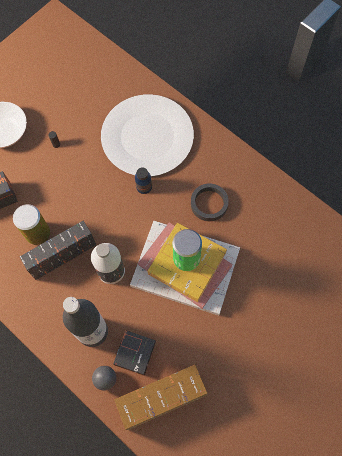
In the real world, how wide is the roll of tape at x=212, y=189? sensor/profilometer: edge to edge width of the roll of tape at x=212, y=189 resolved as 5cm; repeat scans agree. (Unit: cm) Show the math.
Physical size ≈ 5.0 cm (your figure)
There's nothing to calculate: the width is 5.0 cm.
